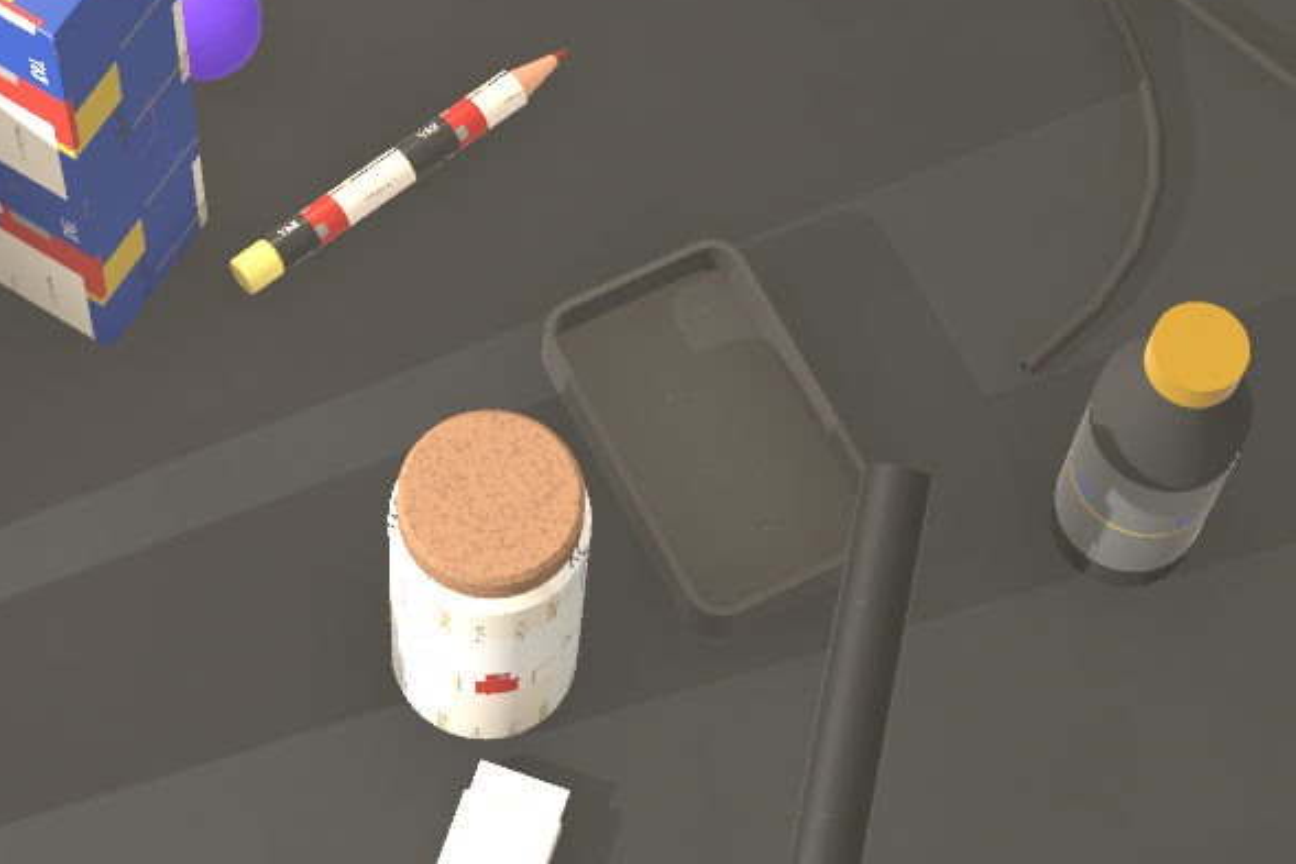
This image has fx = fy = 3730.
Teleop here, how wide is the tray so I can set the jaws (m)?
0.08 m
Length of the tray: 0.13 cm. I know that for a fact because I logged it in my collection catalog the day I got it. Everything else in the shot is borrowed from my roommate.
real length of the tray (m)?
0.13 cm can't be right. It looks like about 0.13 m.
